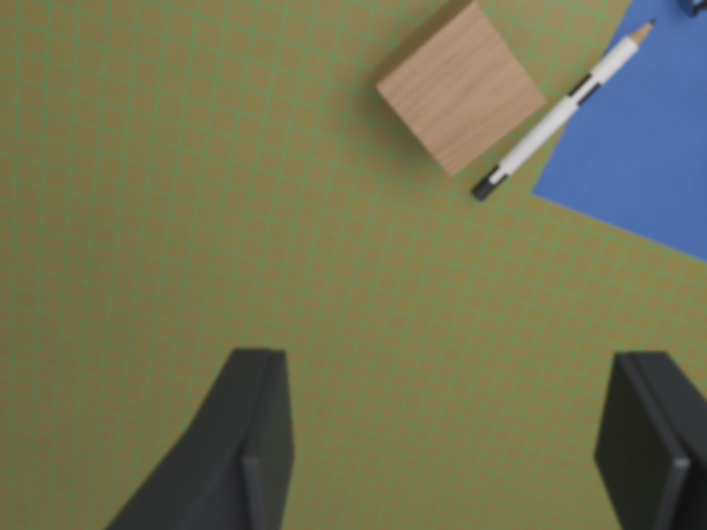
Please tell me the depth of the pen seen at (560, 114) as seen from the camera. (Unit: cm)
34.4 cm

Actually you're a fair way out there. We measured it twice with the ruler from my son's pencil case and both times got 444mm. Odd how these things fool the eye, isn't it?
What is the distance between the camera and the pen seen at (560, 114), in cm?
44.4 cm

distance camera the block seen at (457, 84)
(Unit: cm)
37.9 cm

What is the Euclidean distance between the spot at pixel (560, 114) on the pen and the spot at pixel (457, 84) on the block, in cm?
10.6 cm

